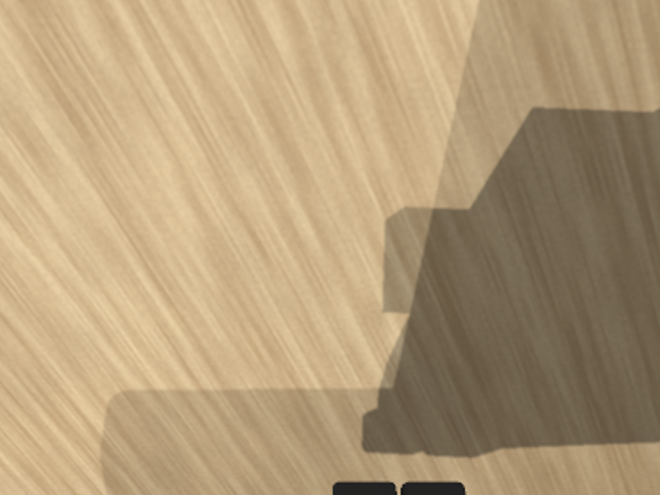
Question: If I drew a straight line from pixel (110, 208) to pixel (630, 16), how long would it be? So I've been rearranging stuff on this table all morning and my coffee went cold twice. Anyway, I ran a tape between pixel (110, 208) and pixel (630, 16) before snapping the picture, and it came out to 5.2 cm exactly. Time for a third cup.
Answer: 5.2 cm

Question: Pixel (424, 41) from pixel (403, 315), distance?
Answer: 2.9 cm

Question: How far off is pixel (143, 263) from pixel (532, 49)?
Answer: 4.4 cm

